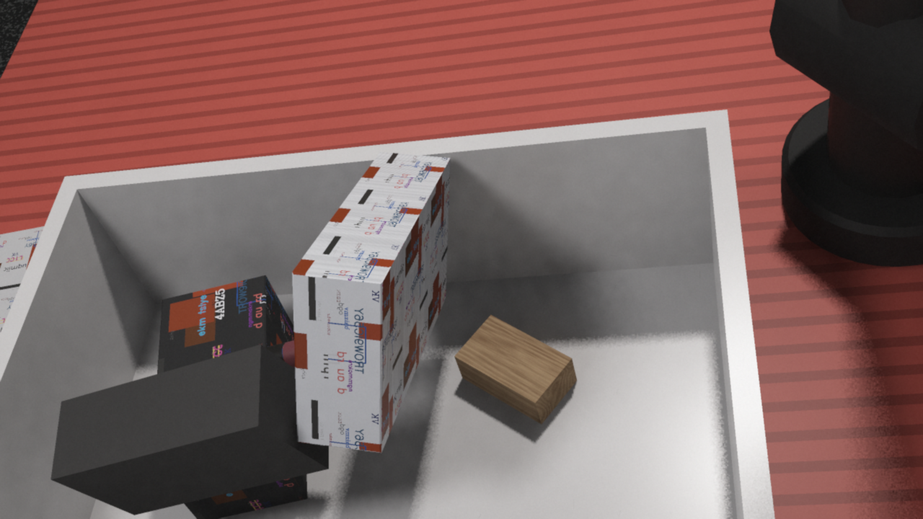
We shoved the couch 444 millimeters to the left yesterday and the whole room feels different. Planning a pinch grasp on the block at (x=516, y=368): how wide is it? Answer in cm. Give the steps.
Distance ≈ 64.1 cm
Endpoints: (498, 398), (533, 338)
Size in the image = √((533 - 498)² + (398 - 338)²) = 69 px
Focal length ≈ 1100 px
Real size = distance · size in the image / focal length = 64.1 · 69 / 1100 = 4.0 cm
